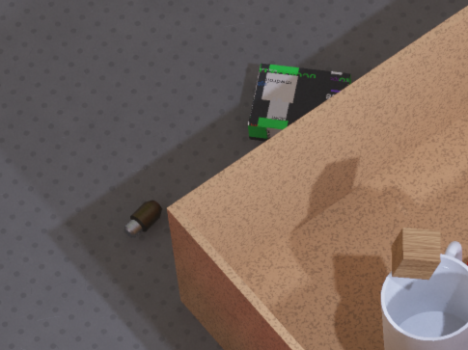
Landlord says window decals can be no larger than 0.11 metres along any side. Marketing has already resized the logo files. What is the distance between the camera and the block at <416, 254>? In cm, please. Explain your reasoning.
Physical span: about 4.4 cm
Edges: (392, 253), (440, 253)
Span in the image = 440 - 392 = 48 px
Focal length: about 4240 px
Distance from the camera = focal length * physical span / span in the image = 4240 * 4.4 / 48 = 388.7 cm
